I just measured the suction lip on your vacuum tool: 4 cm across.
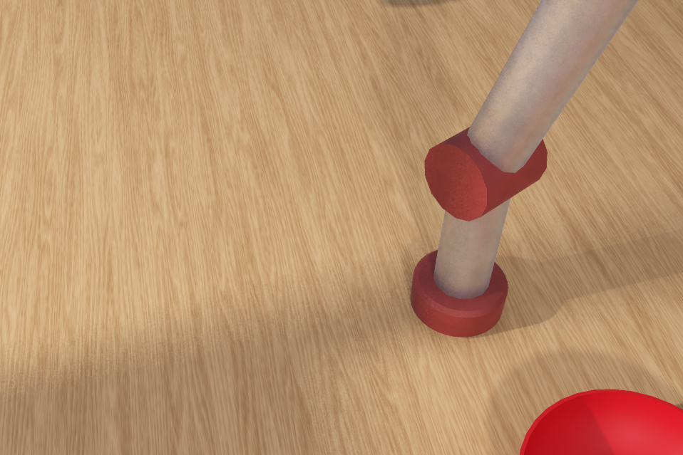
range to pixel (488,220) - 64.2 cm.
